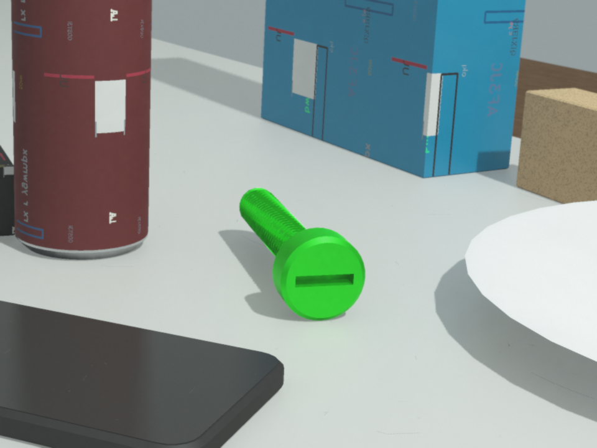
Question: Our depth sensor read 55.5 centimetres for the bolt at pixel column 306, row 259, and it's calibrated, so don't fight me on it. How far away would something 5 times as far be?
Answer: 277.5 centimetres.

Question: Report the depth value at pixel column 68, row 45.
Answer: About 60 centimetres.

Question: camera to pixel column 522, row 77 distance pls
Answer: About 800.5 centimetres.

